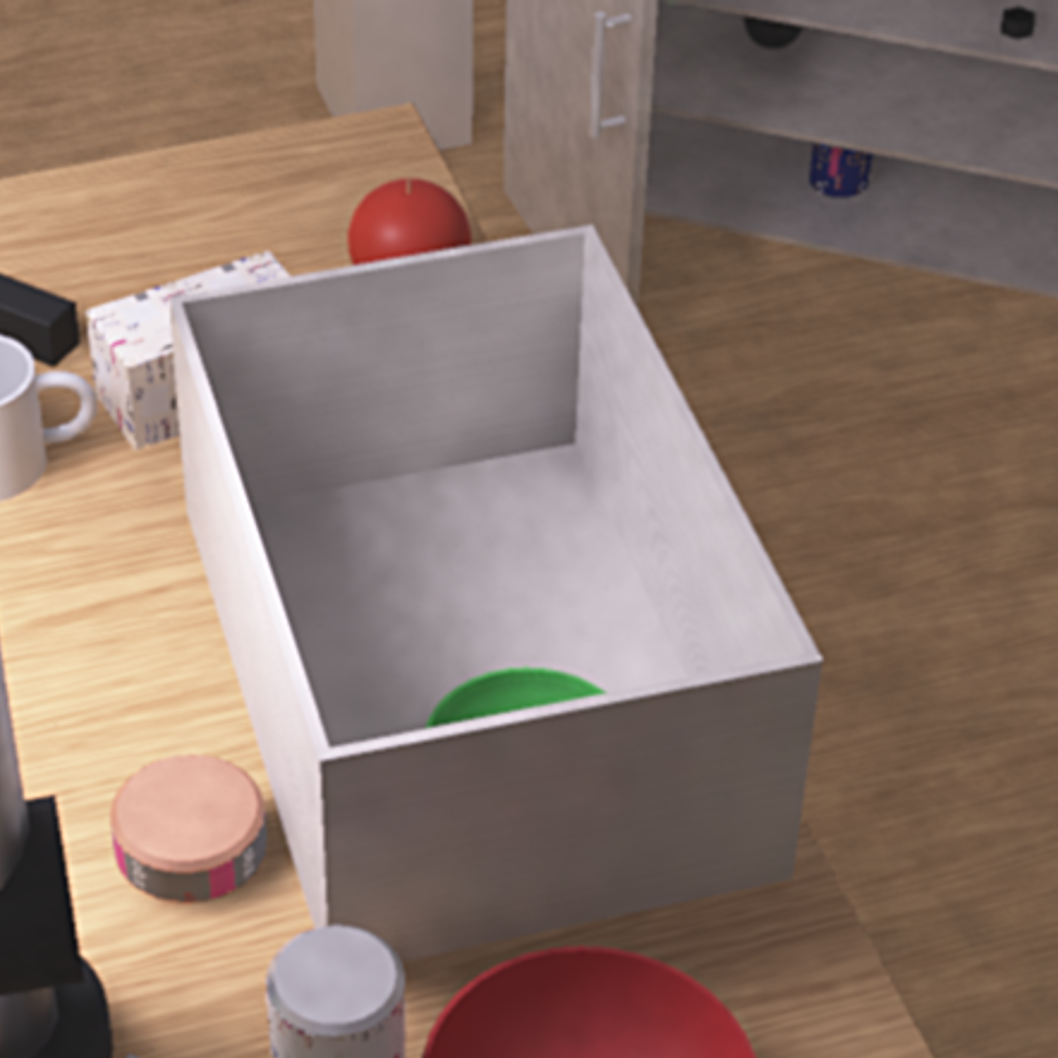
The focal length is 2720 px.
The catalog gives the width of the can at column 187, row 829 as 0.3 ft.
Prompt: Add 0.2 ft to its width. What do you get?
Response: 0.5 ft

